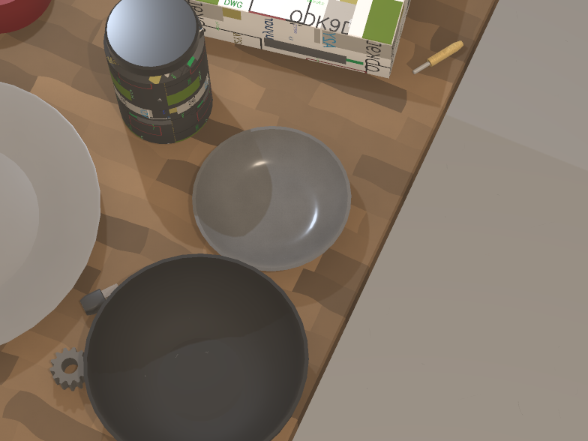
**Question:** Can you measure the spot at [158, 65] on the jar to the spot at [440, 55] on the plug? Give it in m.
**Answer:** About 0.29 m

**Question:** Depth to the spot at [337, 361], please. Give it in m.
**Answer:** About 2.15 m

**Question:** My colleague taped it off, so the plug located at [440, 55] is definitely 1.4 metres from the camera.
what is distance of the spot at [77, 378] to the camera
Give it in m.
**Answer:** About 1.27 m

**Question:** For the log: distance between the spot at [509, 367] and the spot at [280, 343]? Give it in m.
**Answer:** About 0.93 m

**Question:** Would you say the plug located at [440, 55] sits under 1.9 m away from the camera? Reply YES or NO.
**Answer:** YES

